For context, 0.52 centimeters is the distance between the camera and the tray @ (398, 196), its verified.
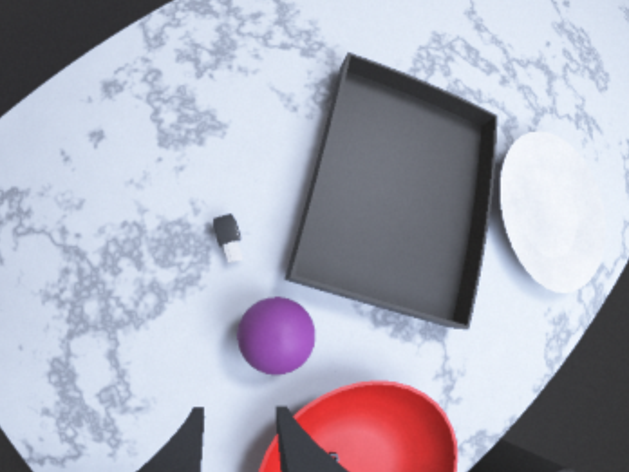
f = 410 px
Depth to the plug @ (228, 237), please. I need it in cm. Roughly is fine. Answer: around 30 centimeters
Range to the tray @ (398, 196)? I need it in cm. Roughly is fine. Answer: Roughly 35 centimeters. The 0.52 centimeters figure must have the wrong number or unit.
